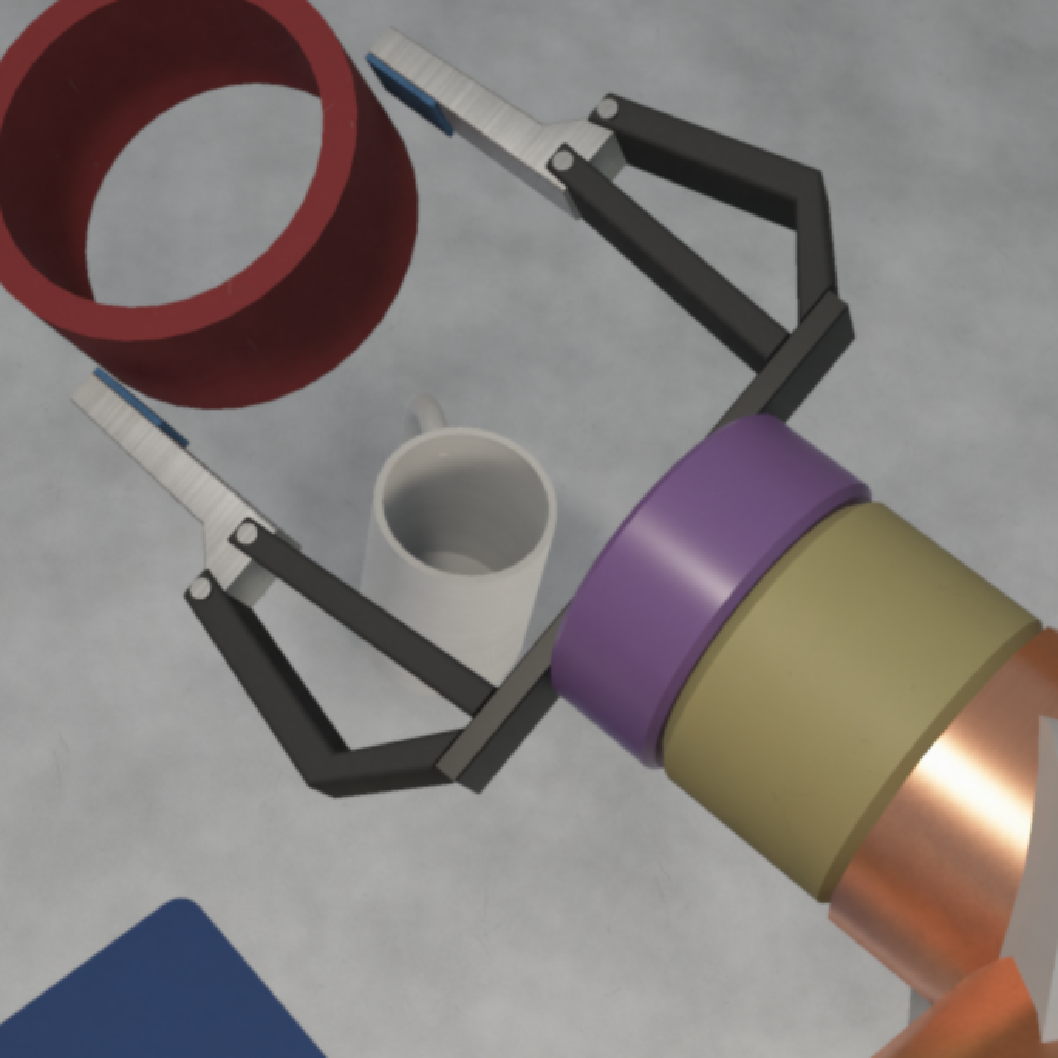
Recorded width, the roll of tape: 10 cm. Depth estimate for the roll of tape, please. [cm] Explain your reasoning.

True size ≈ 10.0 cm, as given
Endpoints: (23, 32), (373, 328)
Size in pixels = √((373 − 23)² + (328 − 32)²) = 458 px
Focal length ≈ 2130 px
Depth = focal length × true size ÷ size in pixels = 2130 × 10.0 ÷ 458 = 46.5 cm
